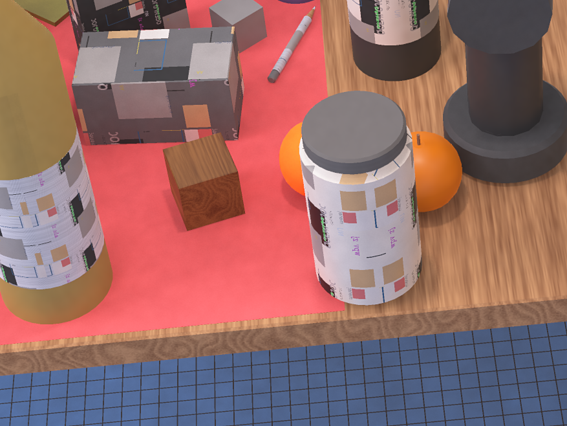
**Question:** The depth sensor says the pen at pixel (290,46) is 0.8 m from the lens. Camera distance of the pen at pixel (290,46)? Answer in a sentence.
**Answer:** The scene depth at the pen at pixel (290,46) is 0.8 m.

